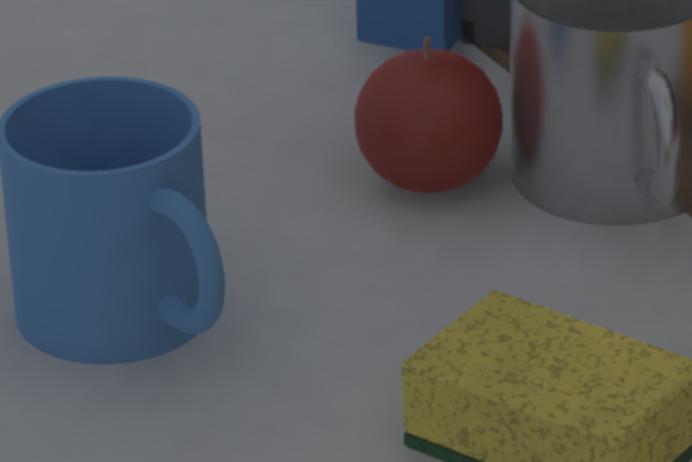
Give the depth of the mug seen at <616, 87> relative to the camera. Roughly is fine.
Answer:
about 135 cm
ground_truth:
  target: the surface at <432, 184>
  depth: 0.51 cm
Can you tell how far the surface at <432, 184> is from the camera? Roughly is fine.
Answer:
Roughly 139 cm. The 0.51 cm figure must have the wrong number or unit.
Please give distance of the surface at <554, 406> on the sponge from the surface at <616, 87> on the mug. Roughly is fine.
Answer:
about 20 cm
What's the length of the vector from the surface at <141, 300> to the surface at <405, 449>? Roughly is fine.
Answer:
about 12 cm
